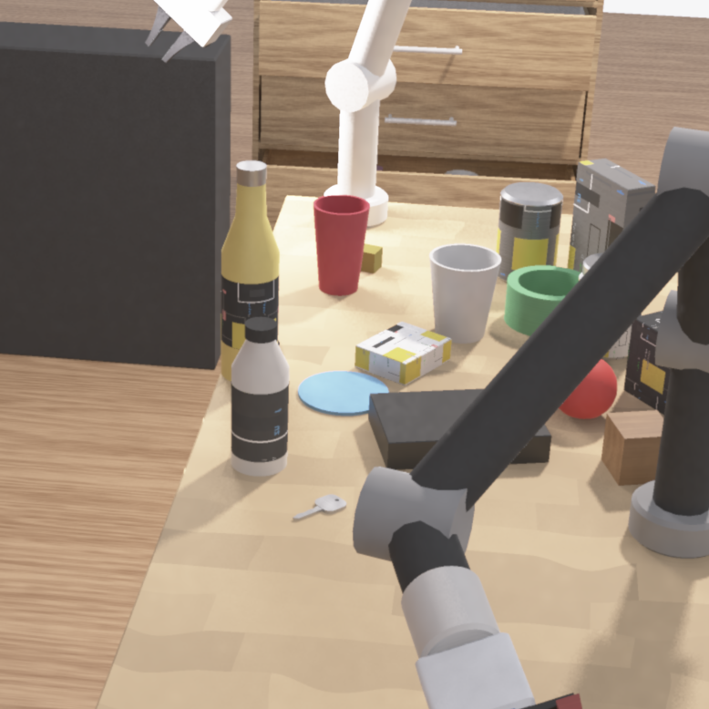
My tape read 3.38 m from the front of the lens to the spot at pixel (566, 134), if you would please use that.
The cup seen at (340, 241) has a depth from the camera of 1.86 m.
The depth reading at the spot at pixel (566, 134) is 3.38 m.
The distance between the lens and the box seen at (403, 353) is 1.7 m.
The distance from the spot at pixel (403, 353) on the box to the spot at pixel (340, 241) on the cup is 0.21 m.
